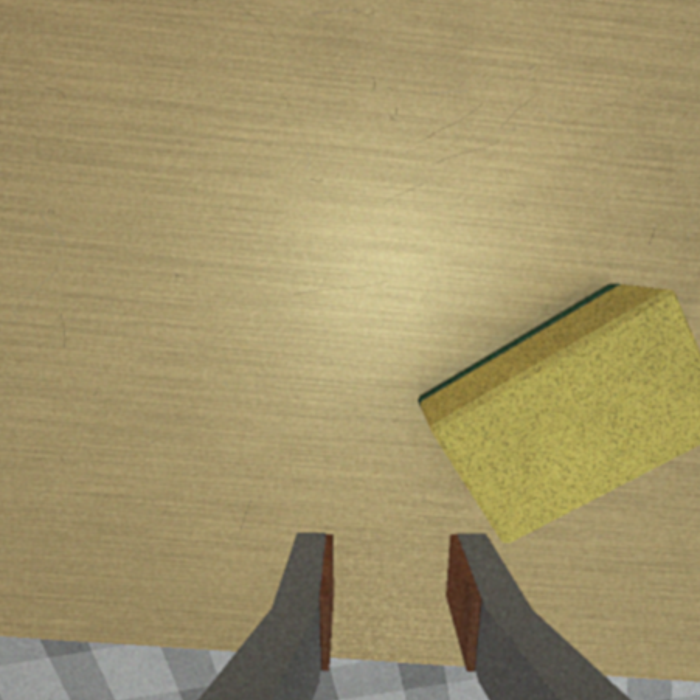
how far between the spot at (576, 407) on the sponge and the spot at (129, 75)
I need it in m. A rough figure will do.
0.19
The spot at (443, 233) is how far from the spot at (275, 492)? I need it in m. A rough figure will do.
0.13
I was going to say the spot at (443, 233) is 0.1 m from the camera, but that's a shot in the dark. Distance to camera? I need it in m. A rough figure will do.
0.16
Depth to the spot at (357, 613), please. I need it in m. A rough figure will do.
0.2
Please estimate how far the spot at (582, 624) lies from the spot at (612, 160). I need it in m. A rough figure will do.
0.21
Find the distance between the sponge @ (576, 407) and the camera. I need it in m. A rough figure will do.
0.14
